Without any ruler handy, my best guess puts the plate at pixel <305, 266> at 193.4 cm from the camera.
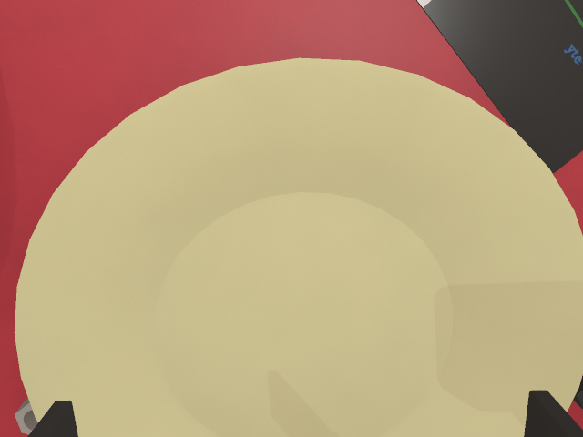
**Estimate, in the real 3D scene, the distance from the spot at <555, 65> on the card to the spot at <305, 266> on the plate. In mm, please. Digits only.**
113

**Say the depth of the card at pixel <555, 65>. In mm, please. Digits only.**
157

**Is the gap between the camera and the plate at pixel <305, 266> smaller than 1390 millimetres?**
Yes

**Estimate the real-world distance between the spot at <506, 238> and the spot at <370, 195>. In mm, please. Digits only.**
51

